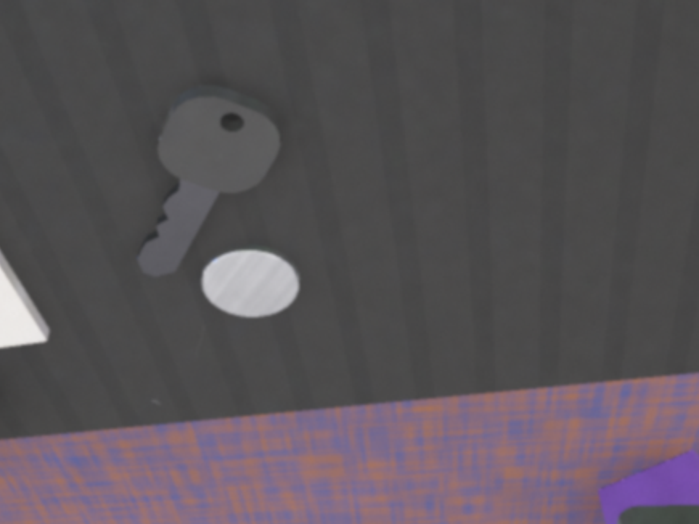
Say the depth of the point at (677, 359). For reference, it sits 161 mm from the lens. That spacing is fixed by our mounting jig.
161 mm.
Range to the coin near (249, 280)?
142 mm.
